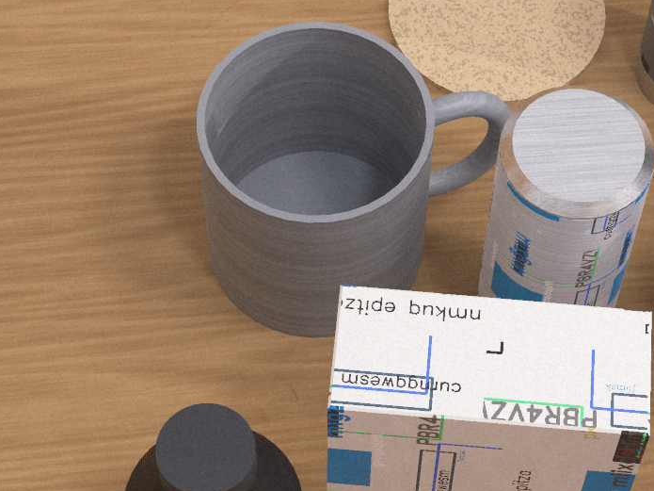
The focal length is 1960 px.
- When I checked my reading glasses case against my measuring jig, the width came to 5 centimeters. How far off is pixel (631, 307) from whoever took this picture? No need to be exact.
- 78 centimeters
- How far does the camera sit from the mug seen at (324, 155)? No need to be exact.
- 81 centimeters
